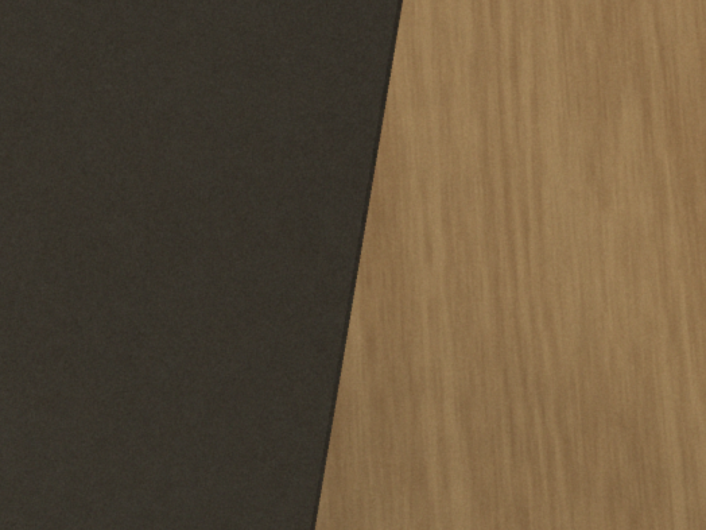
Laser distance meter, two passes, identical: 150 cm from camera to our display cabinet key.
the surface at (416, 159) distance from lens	306 cm.
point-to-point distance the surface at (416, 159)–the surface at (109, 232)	47 cm.
